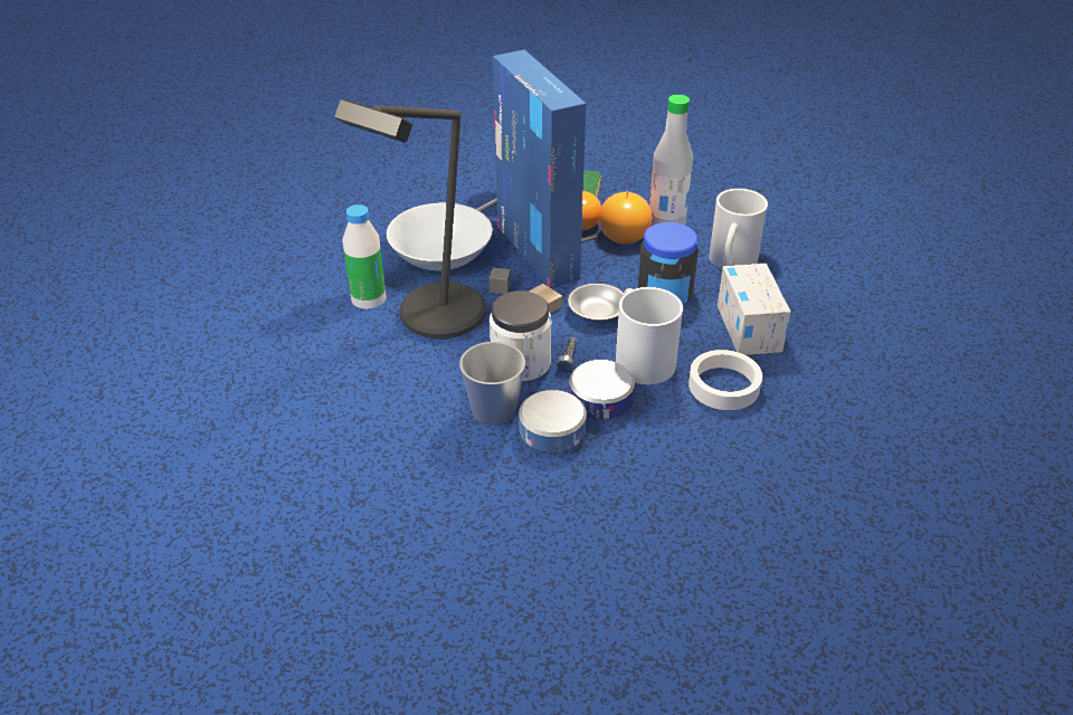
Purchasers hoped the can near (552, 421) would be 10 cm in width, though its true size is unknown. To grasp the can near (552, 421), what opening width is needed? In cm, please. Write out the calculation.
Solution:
Distance from the camera ≈ 126.0 cm
Endpoints: (519, 421), (585, 421)
Span in pixels = 585 - 519 = 66 px
Focal length ≈ 1010 px
Real span = distance from the camera · span in pixels / focal length = 126.0 · 66 / 1010 = 8.2 cm
